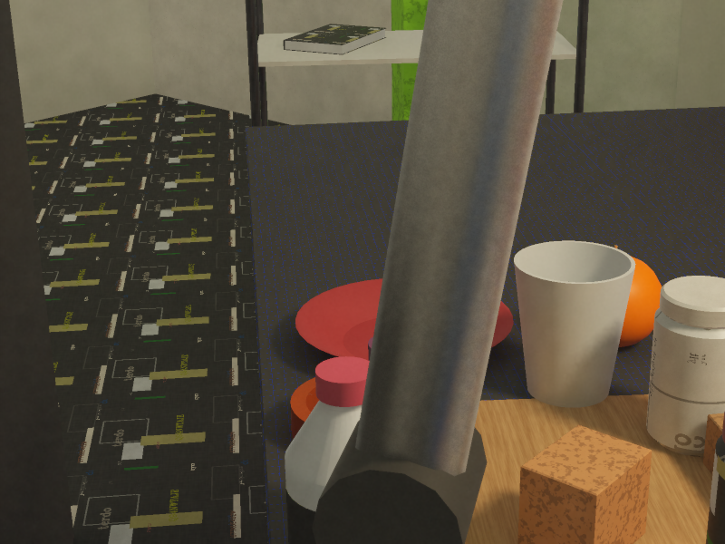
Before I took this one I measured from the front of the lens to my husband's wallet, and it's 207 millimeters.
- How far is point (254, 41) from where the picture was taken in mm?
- 2188 millimetres.
